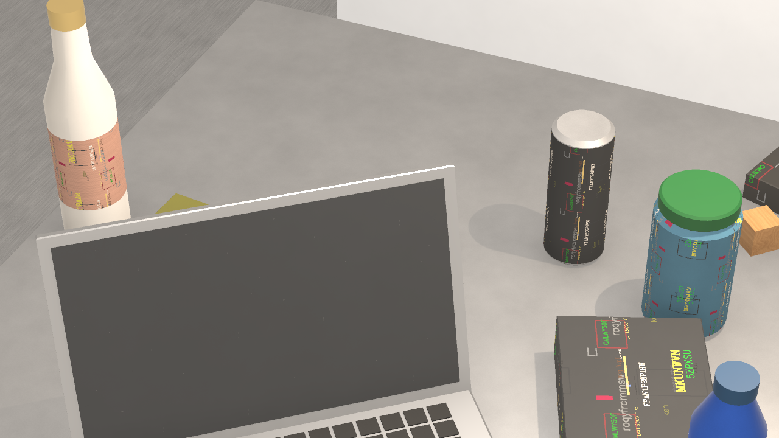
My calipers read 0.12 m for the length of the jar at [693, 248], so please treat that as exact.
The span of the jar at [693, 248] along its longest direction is 0.12 m.
